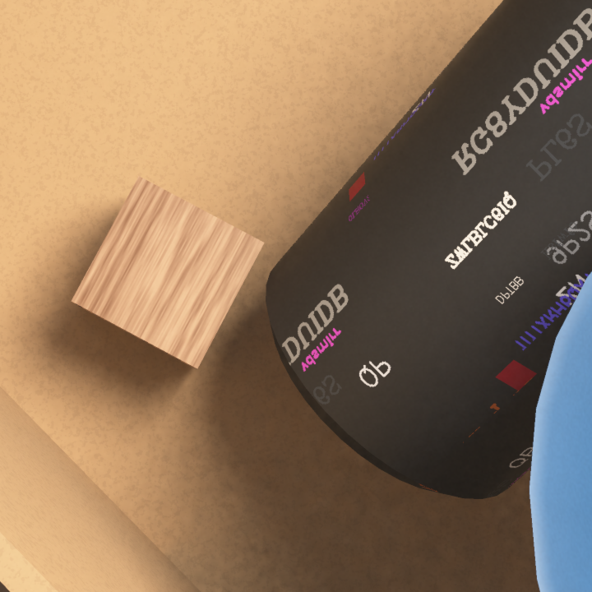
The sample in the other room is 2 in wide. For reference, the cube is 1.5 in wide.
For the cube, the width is 1.5 in.
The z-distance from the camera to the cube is 14 in.
